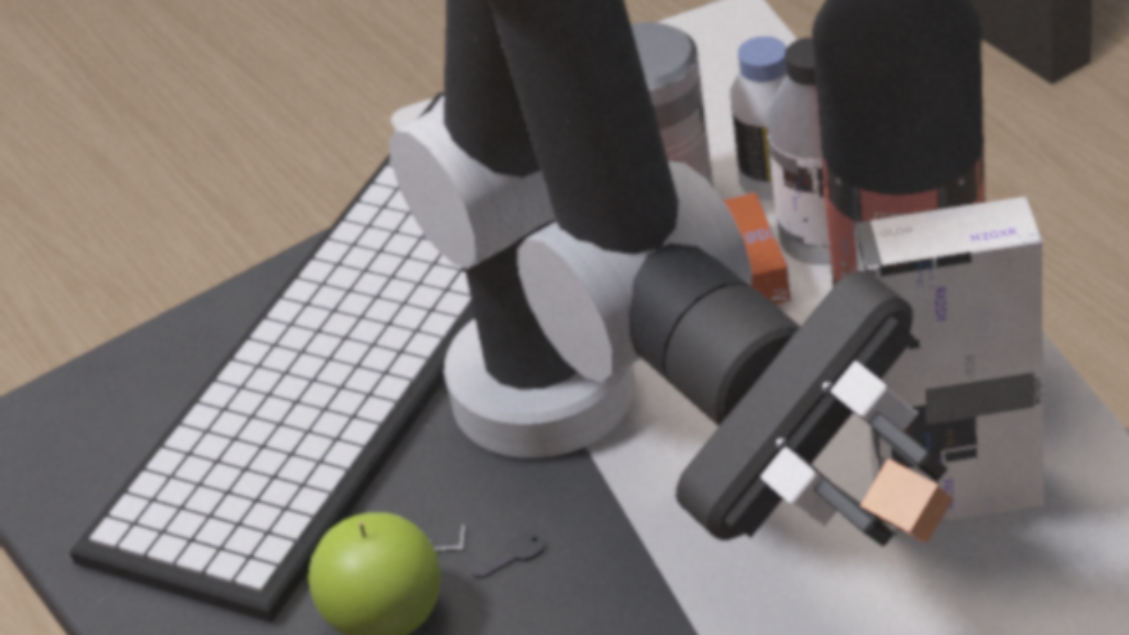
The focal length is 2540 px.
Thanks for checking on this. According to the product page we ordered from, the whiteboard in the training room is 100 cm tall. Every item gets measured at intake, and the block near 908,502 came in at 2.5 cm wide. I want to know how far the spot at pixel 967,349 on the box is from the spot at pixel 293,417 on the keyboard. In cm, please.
30.3 cm.

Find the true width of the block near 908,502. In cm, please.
2.5 cm.

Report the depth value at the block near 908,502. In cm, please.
84.7 cm.

